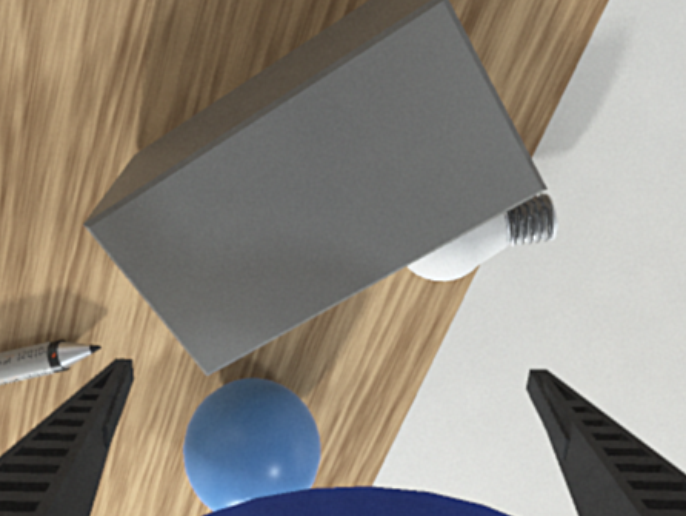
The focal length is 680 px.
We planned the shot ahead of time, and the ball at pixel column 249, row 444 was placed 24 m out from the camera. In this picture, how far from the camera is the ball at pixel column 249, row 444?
Roughly 23.7 cm. The 24 m figure must have the wrong number or unit.
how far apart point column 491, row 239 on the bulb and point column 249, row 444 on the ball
My estimate is 10.8 cm.
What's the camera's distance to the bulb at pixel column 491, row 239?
22.9 cm or so.
